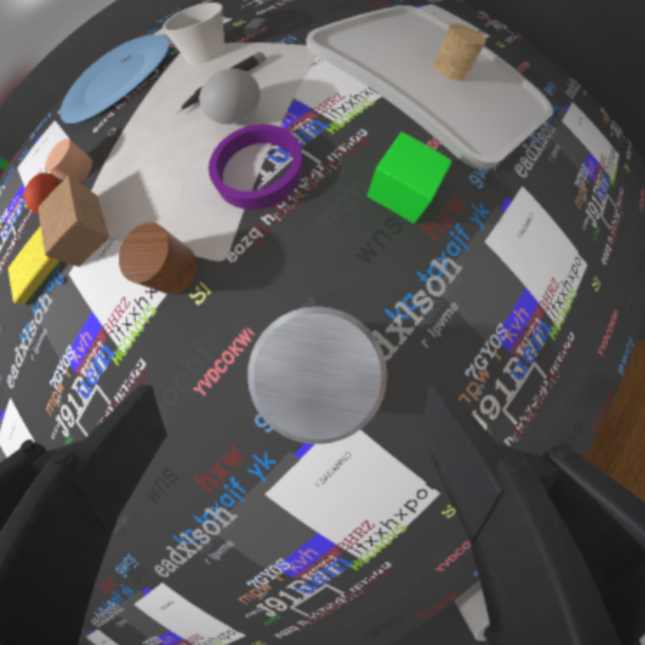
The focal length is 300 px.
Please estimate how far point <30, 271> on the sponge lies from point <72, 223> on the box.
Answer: 12.3 cm
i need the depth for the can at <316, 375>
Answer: 14.8 cm
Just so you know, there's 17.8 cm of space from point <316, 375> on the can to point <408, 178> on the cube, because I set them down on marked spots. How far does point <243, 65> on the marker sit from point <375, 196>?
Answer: 25.9 cm
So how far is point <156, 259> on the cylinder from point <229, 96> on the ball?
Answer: 17.8 cm
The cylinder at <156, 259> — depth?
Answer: 20.3 cm
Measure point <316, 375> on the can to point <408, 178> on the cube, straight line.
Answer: 17.8 cm
